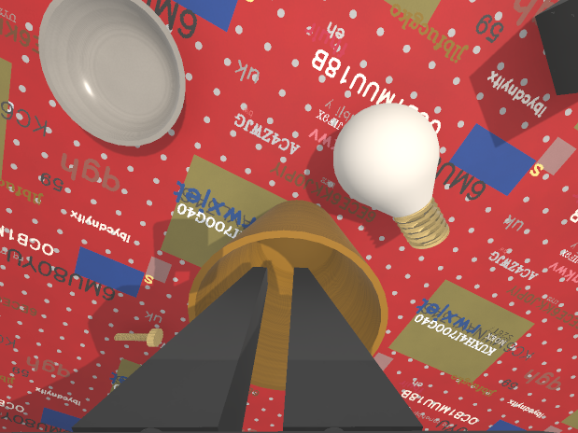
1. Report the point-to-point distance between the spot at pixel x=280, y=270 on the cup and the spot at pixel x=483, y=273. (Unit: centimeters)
16 centimeters
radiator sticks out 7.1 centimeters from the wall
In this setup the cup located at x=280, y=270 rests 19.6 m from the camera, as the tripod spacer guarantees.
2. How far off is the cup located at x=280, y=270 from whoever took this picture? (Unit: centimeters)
About 19.6 centimeters, going by the photo. Is 19.6 m a typo?
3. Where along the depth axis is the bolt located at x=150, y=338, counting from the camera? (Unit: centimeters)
22.1 centimeters
